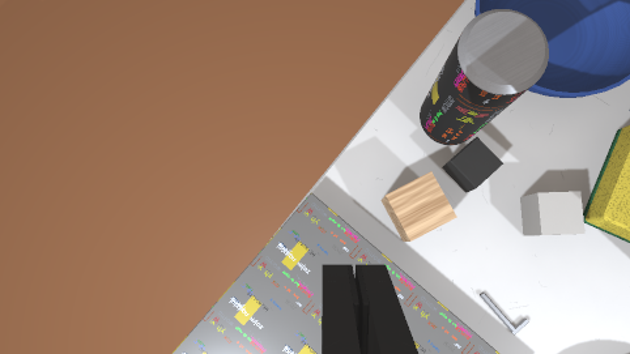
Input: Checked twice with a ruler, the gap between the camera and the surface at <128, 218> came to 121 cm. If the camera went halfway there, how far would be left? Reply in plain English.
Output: Going by the figure you gave, it's 60.5 cm.
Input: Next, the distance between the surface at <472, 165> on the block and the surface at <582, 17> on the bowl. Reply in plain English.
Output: The Euclidean distance from the surface at <472, 165> on the block to the surface at <582, 17> on the bowl measures 18.1 cm.
